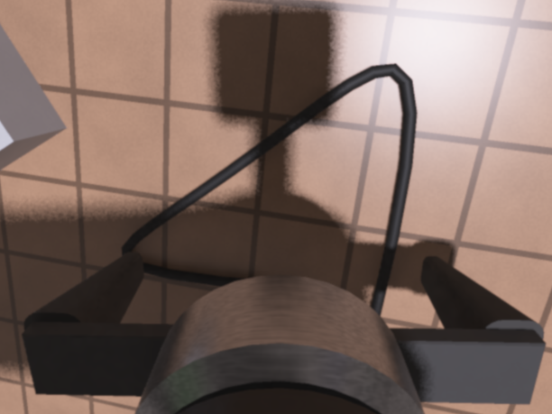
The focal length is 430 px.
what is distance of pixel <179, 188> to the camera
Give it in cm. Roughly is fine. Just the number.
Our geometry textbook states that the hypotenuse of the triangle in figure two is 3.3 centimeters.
17

